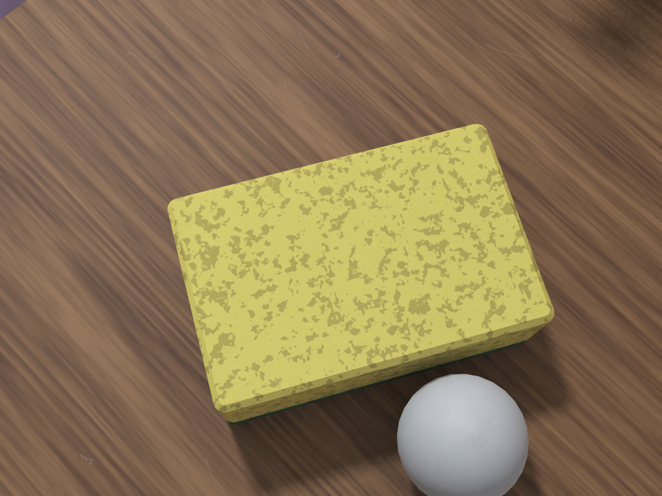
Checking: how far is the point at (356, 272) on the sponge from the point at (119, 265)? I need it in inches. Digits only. 3.8
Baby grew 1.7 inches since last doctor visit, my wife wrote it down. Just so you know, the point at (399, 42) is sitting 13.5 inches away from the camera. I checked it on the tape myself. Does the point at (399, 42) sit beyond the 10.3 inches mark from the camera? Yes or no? yes
